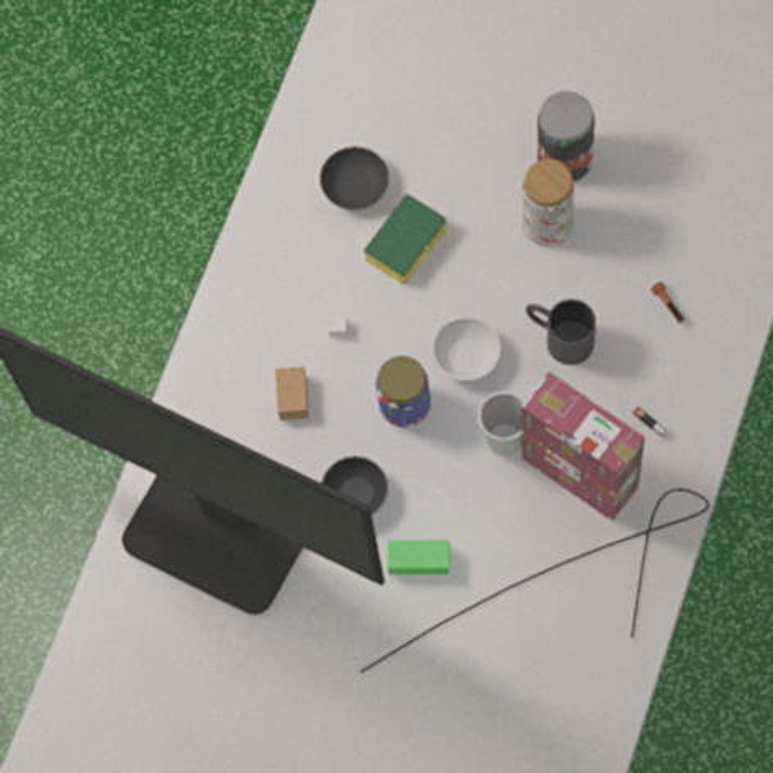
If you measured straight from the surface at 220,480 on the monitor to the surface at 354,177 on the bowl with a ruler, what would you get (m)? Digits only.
0.61
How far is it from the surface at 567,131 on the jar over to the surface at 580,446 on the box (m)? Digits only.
0.47
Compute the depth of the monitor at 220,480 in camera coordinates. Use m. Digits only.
2.92
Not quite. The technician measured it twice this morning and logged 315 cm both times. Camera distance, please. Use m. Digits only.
3.15
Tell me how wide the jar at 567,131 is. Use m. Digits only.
0.08
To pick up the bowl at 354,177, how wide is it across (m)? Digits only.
0.1
